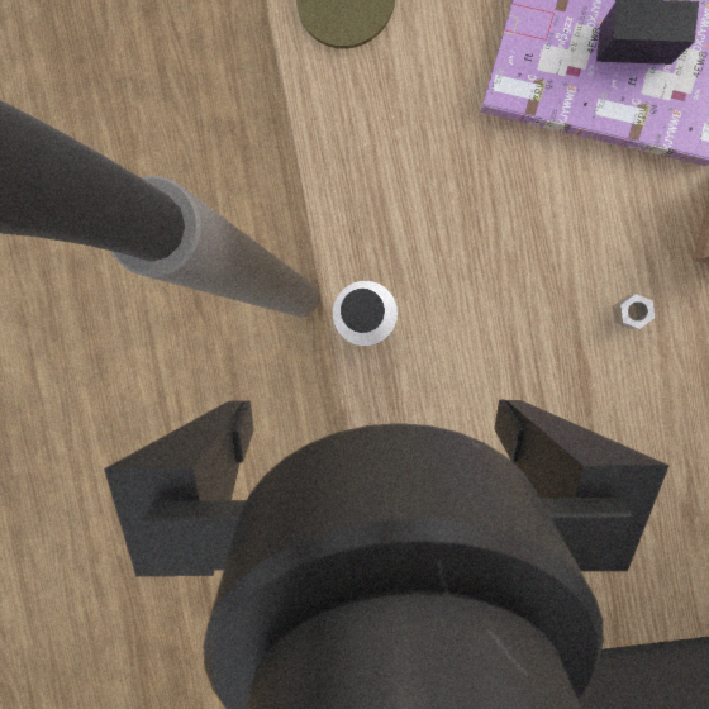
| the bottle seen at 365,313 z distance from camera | 29.2 cm |
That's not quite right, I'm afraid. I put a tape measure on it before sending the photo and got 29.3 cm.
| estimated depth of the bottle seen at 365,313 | 29.3 cm |
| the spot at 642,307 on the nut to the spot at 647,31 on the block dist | 21.3 cm |
